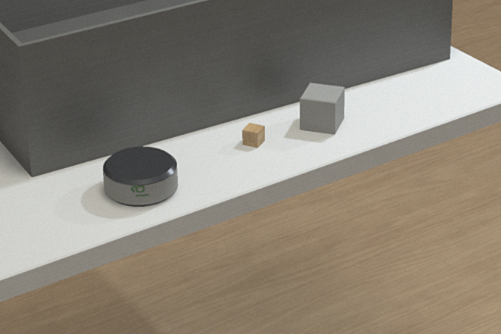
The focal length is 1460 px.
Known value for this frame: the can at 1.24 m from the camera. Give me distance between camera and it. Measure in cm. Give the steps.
Depth ≈ 124.0 cm, as given
No estimate is needed, so the answer is 124.0 cm.
